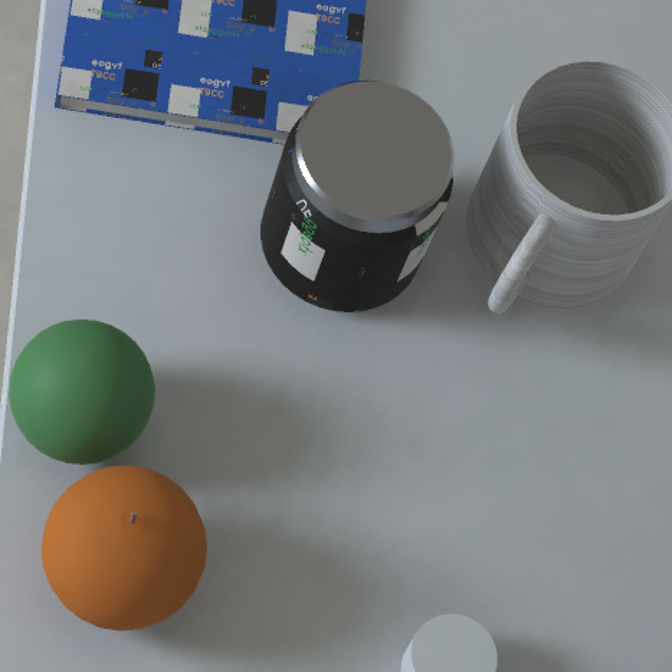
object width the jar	3.1 inches.
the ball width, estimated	2.6 inches.
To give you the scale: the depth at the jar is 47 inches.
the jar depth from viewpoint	47 inches.
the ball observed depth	45.8 inches.
